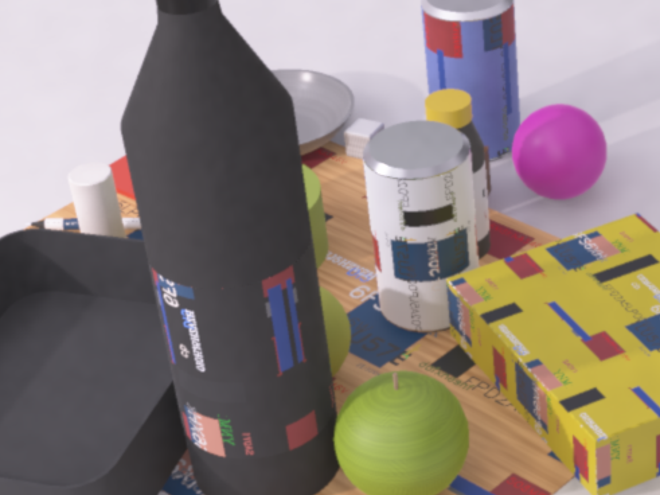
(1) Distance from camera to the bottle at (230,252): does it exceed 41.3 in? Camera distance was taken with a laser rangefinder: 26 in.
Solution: No
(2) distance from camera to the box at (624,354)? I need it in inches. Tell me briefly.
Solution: 29.2 in from the camera.
